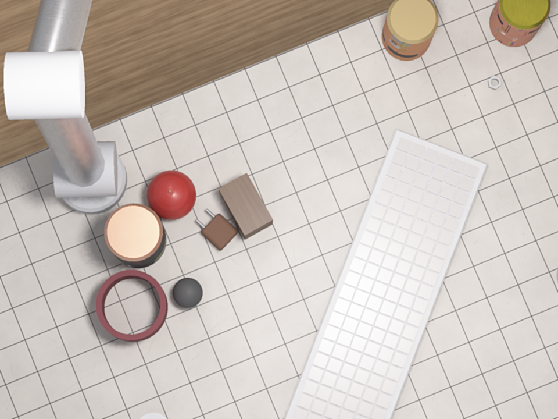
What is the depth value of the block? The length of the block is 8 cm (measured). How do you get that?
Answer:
True span ≈ 8.0 cm, as given
Edge pixels: (232, 181), (259, 231)
Span in pixels = √((259 − 232)² + (231 − 181)²) = 57 px
Focal length ≈ 1980 px
Depth = focal length × true span / span in pixels = 1980 × 8.0 / 57 = 277.9 cm
